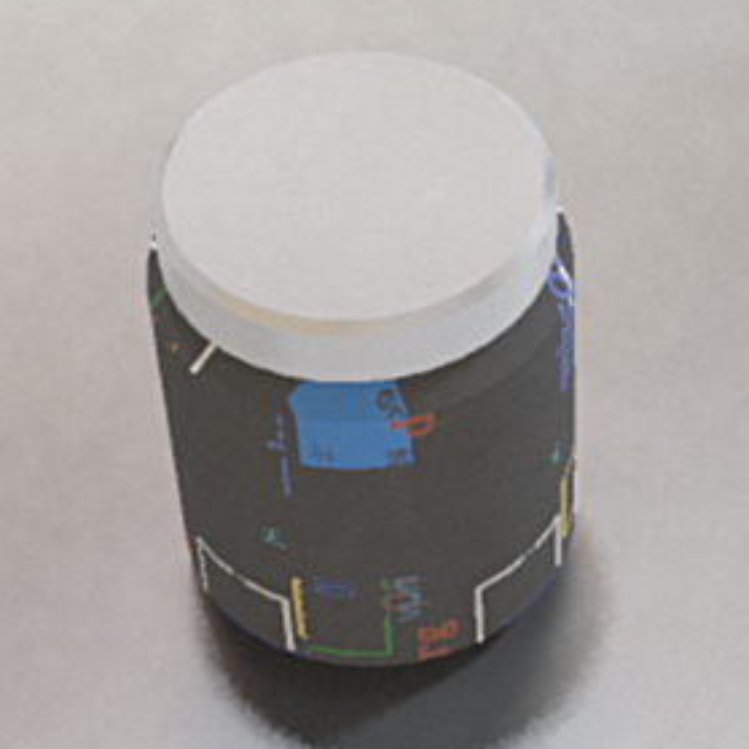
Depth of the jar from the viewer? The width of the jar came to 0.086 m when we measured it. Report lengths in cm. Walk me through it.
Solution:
Real size ≈ 8.6 cm (from the question)
Edge pixels: (160, 361), (574, 355)
Apparent size = sqrt((574 - 160)^2 + (361 - 355)^2) = 414 px
Focal length ≈ 3000 px
Depth = focal length * real size / apparent size = 3000 * 8.6 / 414 = 62.3 cm
